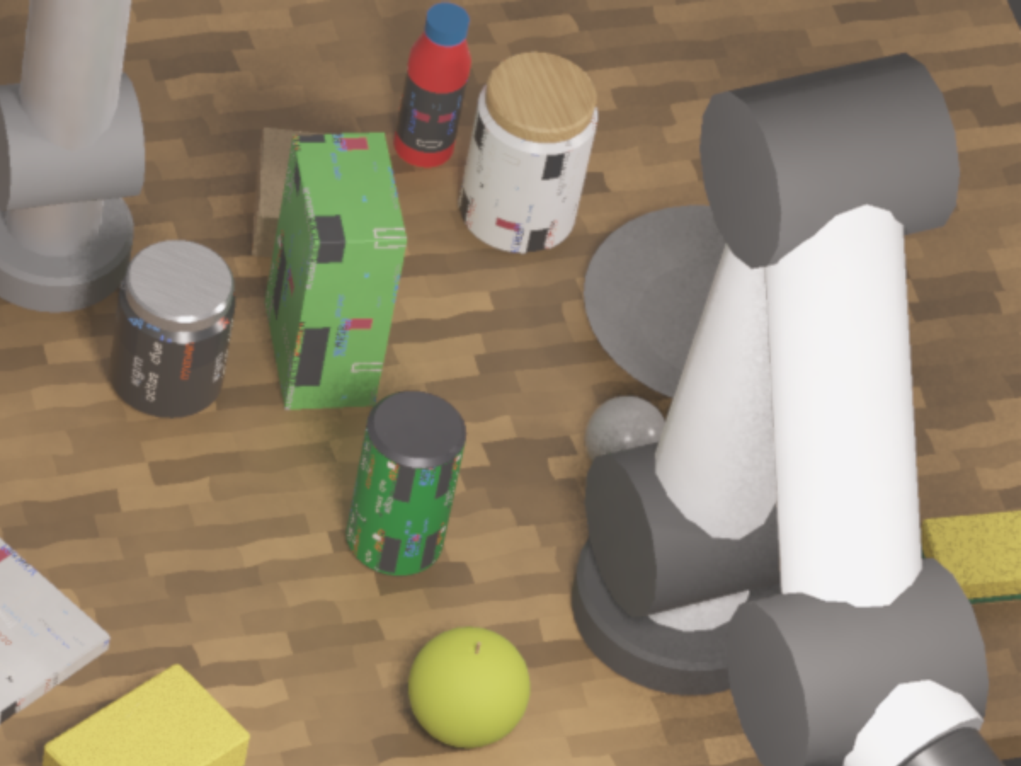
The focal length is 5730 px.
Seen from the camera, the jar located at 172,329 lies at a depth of 3.82 m.
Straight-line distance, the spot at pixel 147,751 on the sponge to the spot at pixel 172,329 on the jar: 0.32 m.
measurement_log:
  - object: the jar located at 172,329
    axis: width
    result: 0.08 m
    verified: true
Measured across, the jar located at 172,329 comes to 0.08 m.
